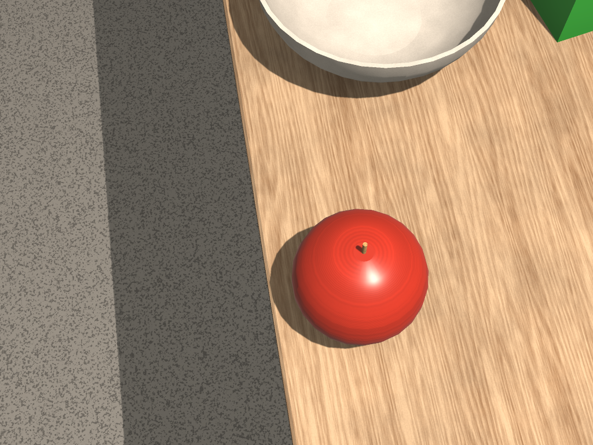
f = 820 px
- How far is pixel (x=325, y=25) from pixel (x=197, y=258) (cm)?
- 97.6 cm
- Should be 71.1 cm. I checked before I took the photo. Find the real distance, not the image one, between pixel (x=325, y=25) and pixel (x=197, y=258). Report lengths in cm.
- 71.1 cm
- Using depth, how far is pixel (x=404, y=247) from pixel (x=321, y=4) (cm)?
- 17.2 cm
